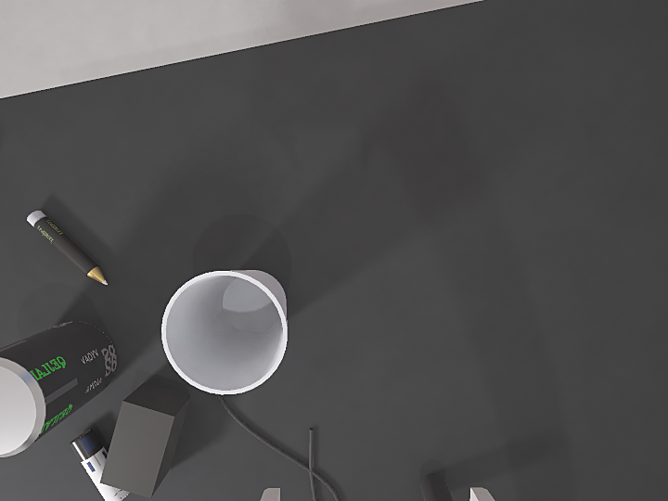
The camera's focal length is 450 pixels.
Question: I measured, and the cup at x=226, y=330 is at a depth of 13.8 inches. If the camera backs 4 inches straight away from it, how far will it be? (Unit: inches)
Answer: 17.8 inches

